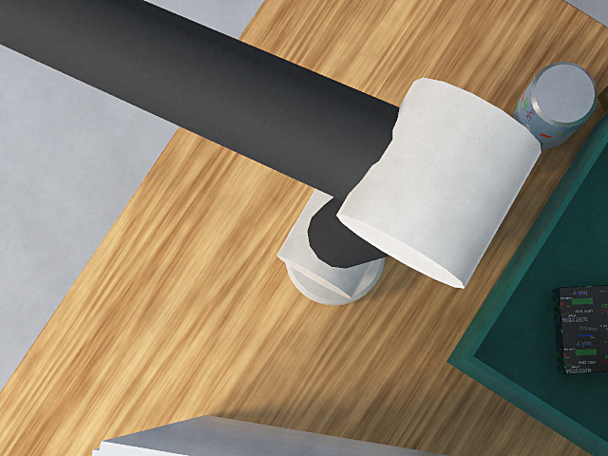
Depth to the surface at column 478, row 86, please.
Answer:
1399mm
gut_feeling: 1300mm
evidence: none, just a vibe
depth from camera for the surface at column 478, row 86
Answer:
1399mm
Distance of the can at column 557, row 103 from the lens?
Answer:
1272mm
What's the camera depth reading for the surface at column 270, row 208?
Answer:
1385mm
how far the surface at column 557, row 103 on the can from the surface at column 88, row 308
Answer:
526mm
